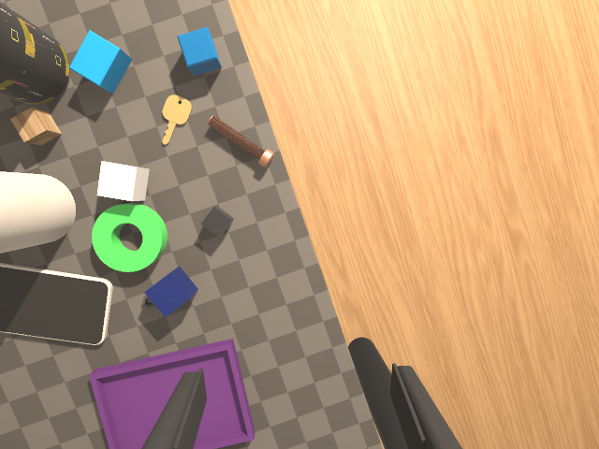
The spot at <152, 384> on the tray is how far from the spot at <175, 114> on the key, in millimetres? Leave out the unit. 299
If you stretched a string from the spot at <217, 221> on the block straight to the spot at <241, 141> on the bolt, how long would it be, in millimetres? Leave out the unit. 86
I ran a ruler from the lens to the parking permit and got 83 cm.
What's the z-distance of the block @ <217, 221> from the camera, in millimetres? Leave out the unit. 378
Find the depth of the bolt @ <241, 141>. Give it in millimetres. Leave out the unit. 381
